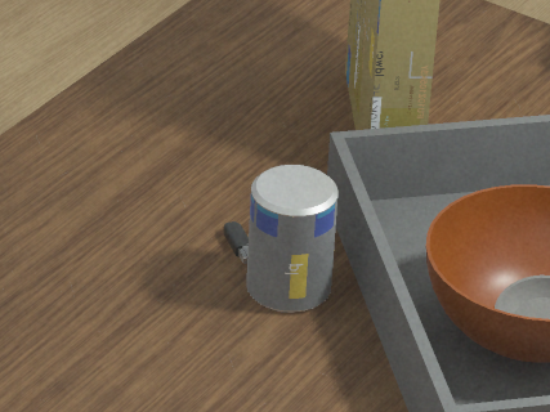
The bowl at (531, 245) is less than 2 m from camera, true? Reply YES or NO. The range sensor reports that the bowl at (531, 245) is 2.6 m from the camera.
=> NO.
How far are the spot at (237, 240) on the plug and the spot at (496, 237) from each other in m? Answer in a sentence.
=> The vector from the spot at (237, 240) on the plug to the spot at (496, 237) has a length of 0.3 m.
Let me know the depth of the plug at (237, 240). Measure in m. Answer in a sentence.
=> The range from the camera to the plug at (237, 240) is 2.6 m.
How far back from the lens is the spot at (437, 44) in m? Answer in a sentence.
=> Measured from the camera, the spot at (437, 44) is 3 m away.
